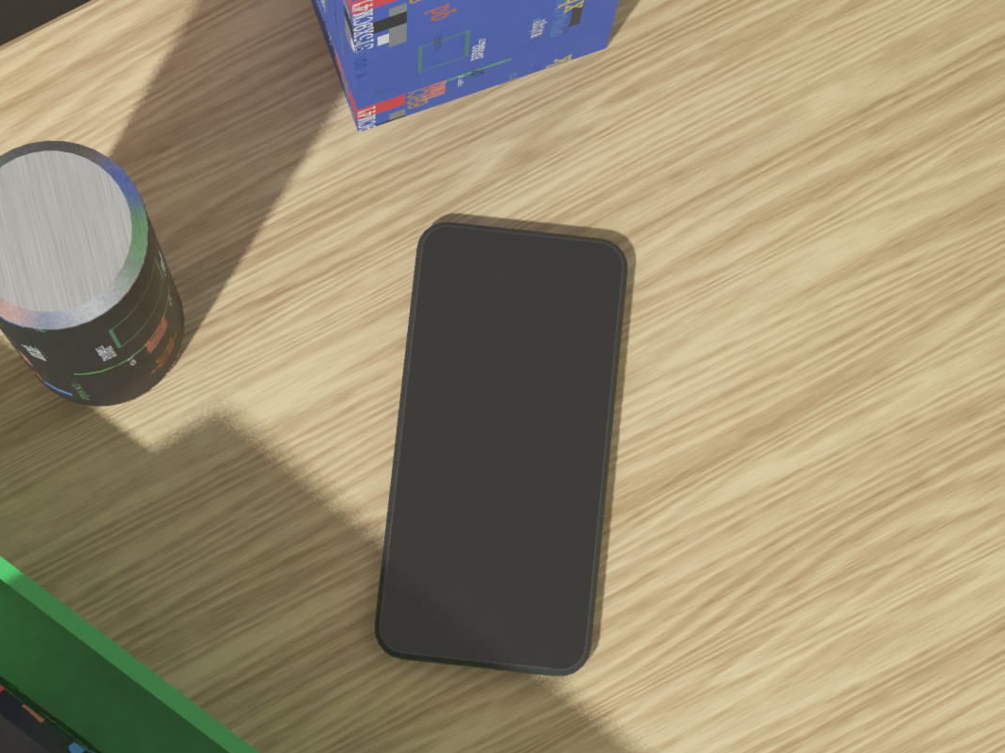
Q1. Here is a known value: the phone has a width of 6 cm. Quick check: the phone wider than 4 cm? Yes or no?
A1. Yes.

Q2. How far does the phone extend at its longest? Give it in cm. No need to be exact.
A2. 12 cm.

